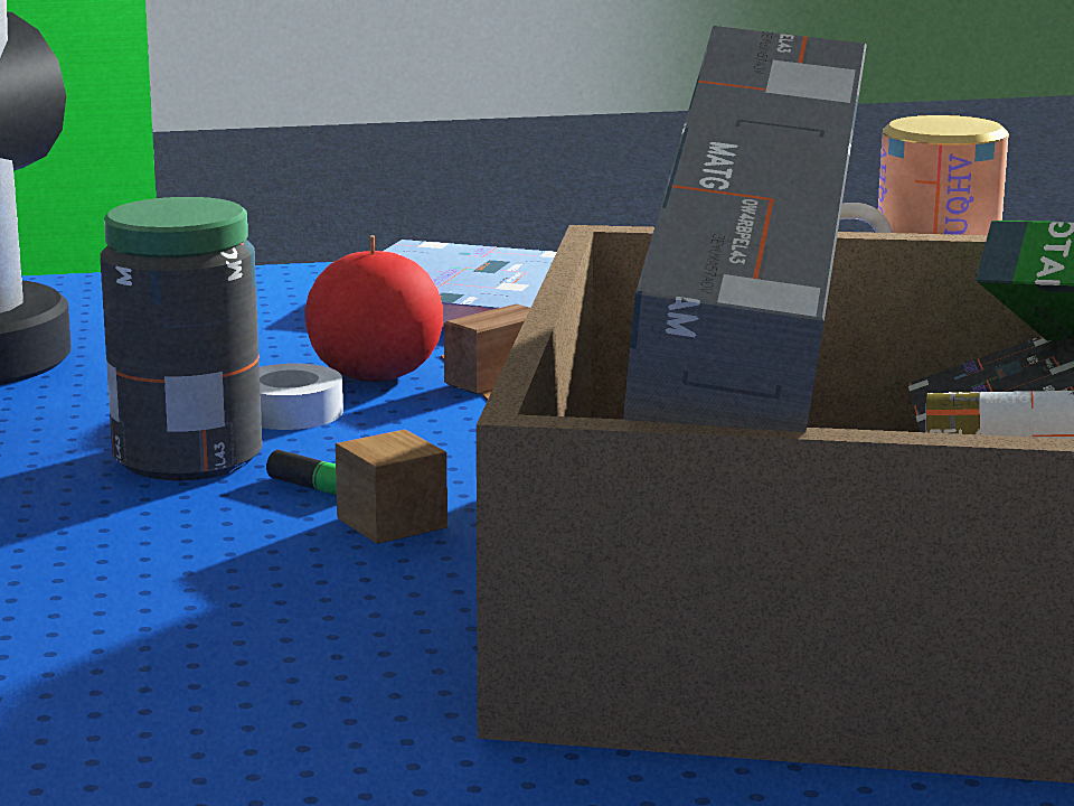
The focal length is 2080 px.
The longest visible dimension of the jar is 13.9 centimeters.
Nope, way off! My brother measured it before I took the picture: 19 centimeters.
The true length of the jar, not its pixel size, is 19 centimeters.
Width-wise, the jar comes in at 10.2 centimeters.
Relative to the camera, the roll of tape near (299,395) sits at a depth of 148.3 centimeters.
